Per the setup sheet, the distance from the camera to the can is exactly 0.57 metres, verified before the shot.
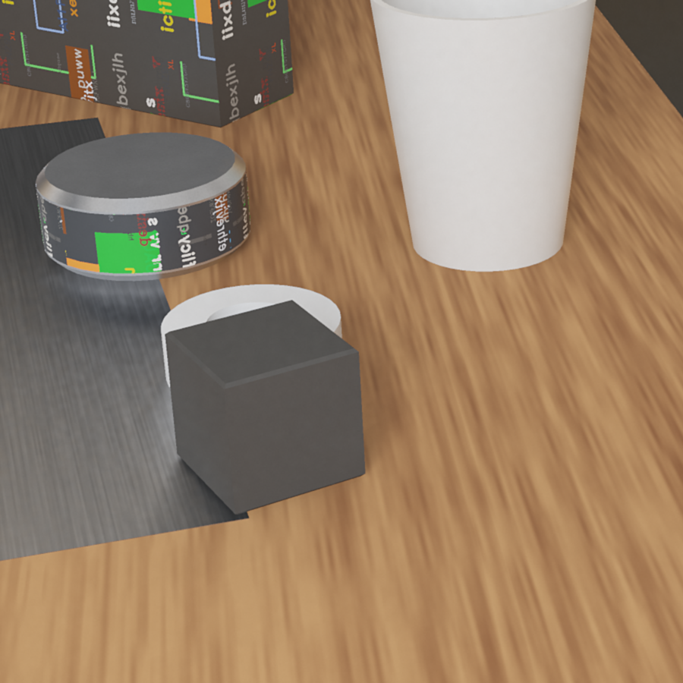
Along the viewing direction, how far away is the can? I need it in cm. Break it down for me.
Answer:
Depth = 57.0 cm (as stated)
So the depth is 57.0 cm.
